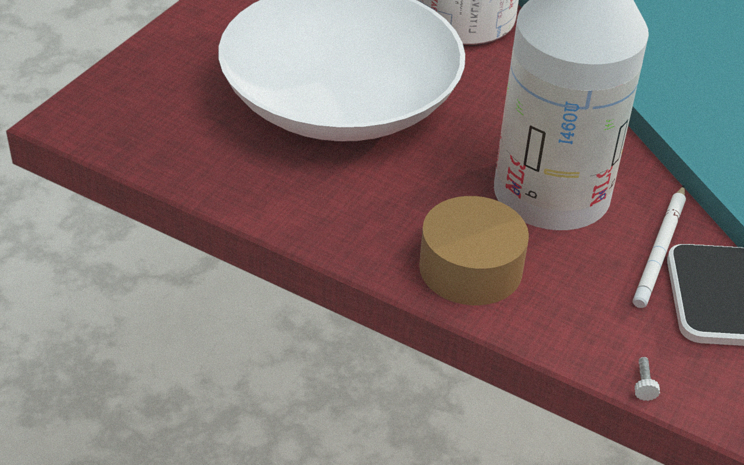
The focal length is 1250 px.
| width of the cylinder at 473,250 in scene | 5.5 centimetres |
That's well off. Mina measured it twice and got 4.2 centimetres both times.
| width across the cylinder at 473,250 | 4.2 centimetres |
